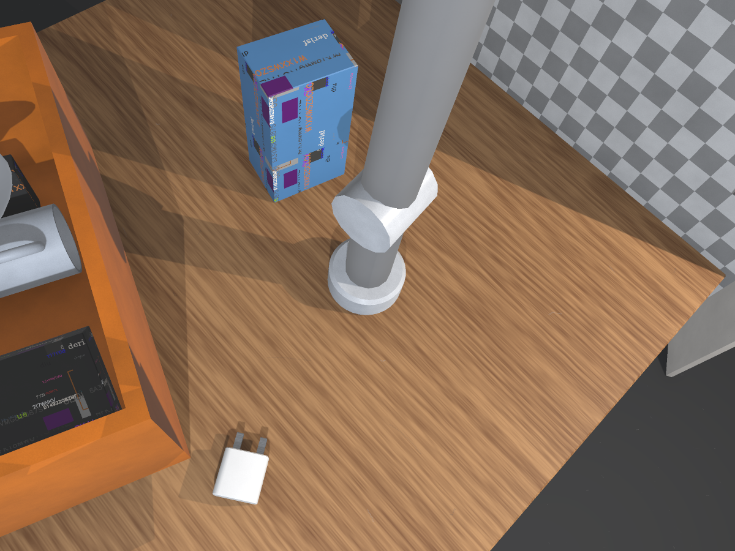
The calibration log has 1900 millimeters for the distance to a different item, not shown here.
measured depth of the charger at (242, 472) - 526 millimeters.
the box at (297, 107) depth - 550 millimeters.
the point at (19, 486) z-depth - 402 millimeters.
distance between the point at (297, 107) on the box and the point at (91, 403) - 313 millimeters.
